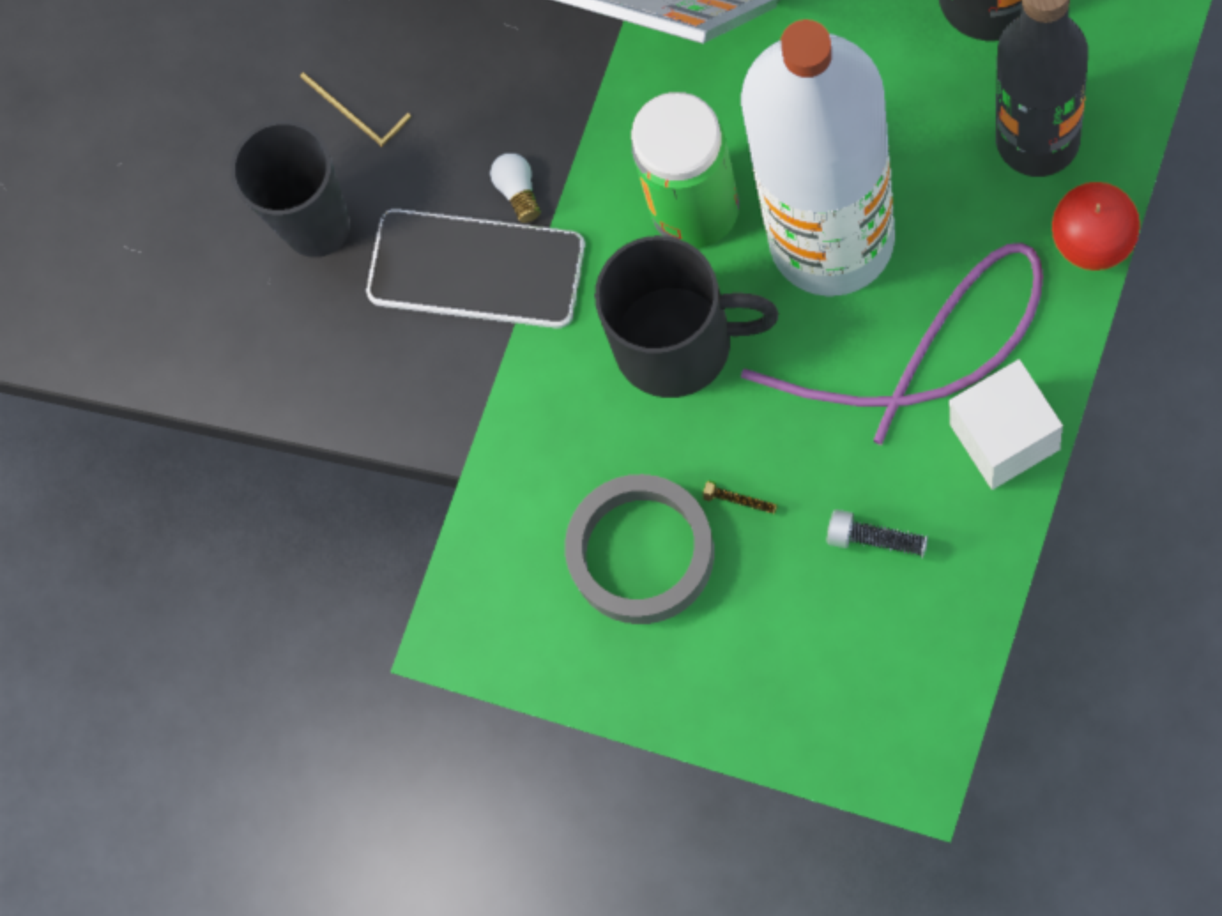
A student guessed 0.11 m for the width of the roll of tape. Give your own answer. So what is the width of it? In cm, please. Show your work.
Depth ≈ 188.6 cm
Opposite edges: (575, 581), (704, 517)
Size in the image = √((704 - 575)² + (581 - 517)²) = 144 px
Focal length ≈ 2810 px
Physical size = depth × size in the image / focal length = 188.6 × 144 / 2810 = 9.7 cm
